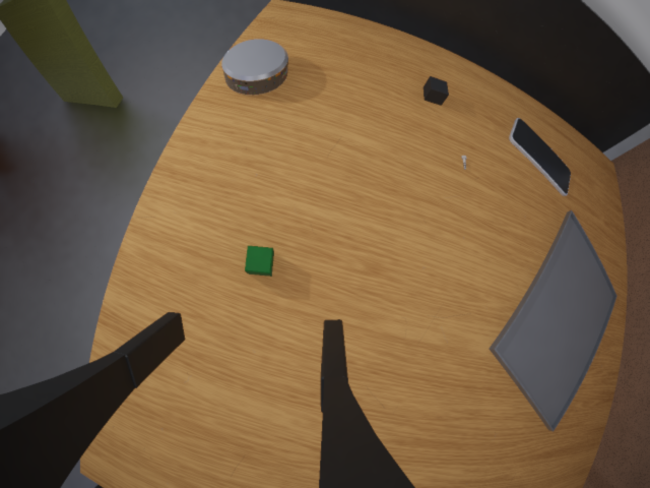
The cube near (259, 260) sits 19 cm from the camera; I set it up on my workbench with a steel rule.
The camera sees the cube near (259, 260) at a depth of 19 cm.
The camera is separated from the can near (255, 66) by 22 cm.
